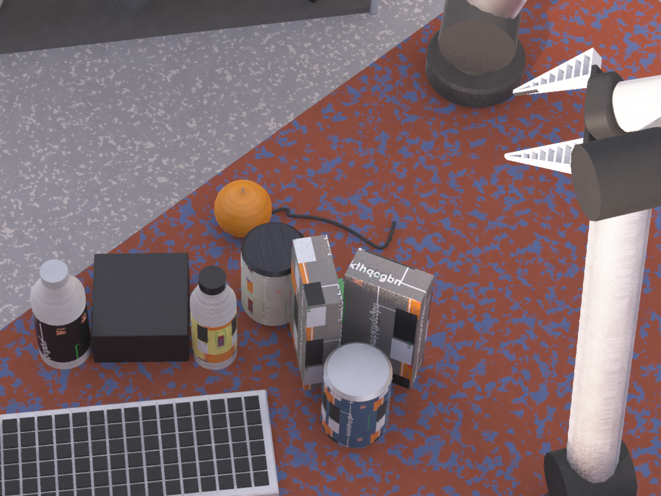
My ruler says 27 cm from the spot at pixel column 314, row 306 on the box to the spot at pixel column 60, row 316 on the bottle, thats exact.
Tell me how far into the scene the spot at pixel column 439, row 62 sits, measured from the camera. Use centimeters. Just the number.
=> 232
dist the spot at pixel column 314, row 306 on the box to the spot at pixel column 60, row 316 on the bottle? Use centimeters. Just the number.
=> 27
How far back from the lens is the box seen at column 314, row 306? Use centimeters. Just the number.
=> 196
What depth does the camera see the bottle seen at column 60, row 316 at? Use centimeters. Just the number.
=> 201
